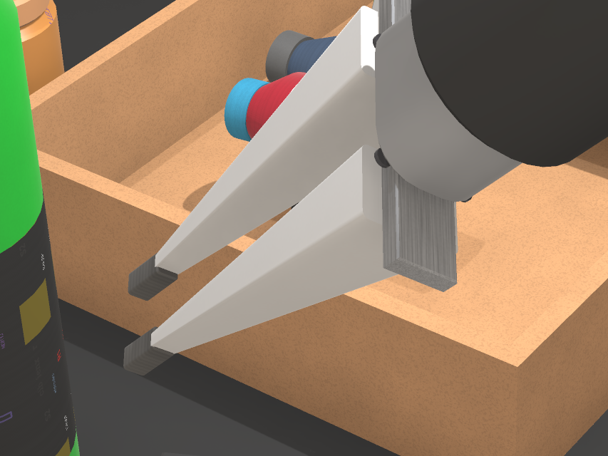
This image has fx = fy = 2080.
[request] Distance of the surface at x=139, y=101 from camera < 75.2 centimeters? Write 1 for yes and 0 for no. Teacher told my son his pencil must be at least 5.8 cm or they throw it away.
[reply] 0.
